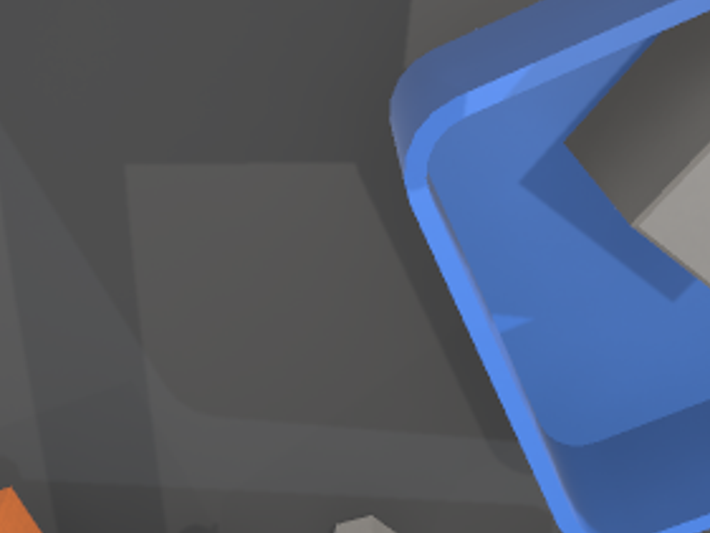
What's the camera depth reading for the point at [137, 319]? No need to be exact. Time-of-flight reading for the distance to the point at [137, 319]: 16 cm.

16 cm

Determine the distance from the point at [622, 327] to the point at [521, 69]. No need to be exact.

6 cm

